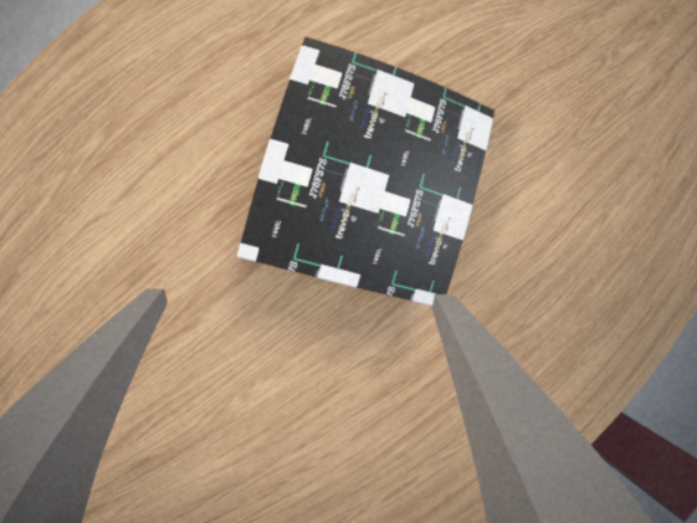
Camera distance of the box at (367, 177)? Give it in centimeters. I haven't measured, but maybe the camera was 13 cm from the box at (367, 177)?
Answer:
20.6
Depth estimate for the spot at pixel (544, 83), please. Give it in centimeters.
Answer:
26.5
